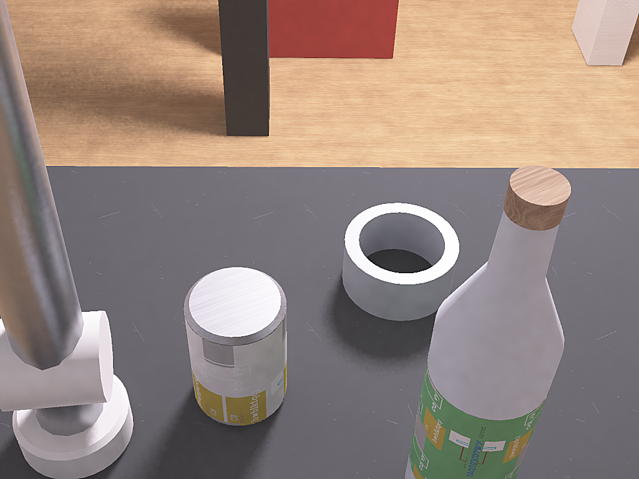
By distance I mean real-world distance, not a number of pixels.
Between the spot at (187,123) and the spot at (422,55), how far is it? roughly 69.4 cm
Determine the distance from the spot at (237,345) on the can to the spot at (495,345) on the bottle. roughly 19.7 cm
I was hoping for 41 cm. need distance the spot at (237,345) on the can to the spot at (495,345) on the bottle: roughly 19.7 cm
